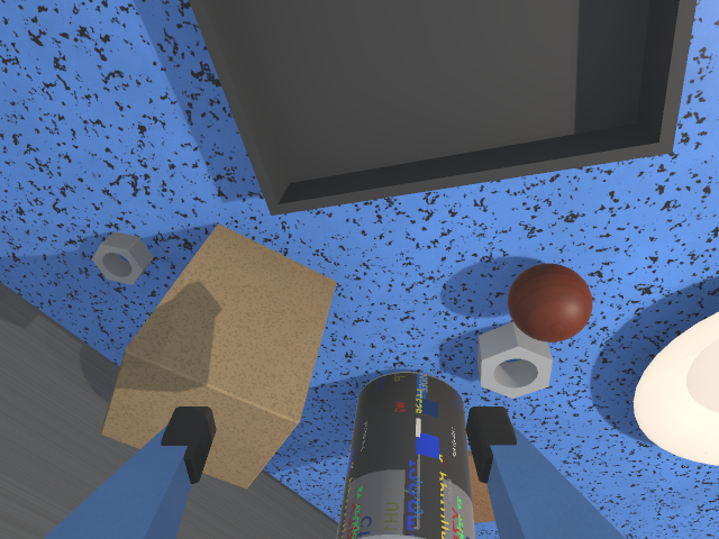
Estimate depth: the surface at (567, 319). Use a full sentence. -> The range from the camera to the surface at (567, 319) is 21.1 cm.
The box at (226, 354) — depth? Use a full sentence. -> The camera is separated from the box at (226, 354) by 19.1 cm.
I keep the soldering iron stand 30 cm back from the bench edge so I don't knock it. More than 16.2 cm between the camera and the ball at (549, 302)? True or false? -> true
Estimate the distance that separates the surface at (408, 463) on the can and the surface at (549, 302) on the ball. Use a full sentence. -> The Euclidean distance from the surface at (408, 463) on the can to the surface at (549, 302) on the ball measures 11.3 cm.
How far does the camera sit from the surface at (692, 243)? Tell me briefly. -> The surface at (692, 243) sits 22.3 cm from the camera.
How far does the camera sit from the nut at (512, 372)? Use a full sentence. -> The distance between the lens and the nut at (512, 372) is 27.8 cm.
